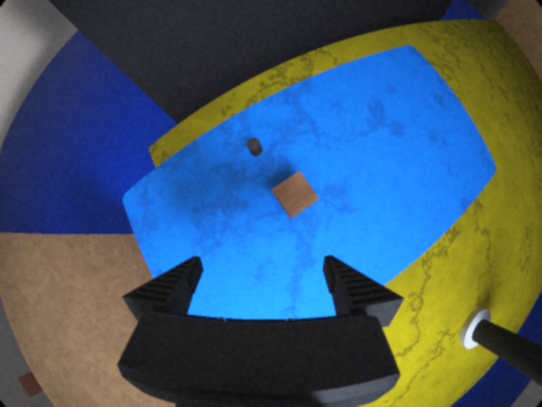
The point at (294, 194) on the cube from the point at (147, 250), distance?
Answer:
roughly 254 millimetres
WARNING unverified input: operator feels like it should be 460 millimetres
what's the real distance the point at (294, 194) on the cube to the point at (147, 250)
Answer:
roughly 254 millimetres
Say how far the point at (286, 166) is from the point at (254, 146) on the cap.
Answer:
roughly 54 millimetres
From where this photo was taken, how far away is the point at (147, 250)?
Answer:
roughly 296 millimetres
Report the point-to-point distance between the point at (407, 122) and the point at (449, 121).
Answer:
roughly 117 millimetres
